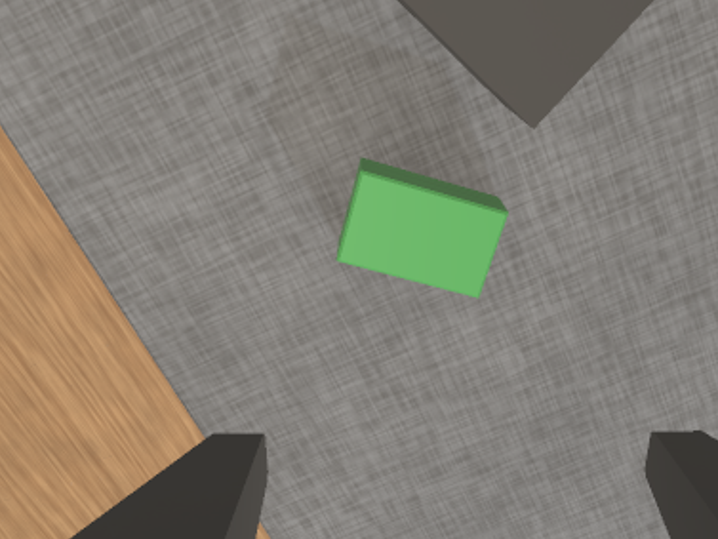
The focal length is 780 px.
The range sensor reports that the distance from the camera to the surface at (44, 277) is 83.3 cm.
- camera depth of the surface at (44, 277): 83.3 cm
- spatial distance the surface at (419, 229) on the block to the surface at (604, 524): 14.5 cm
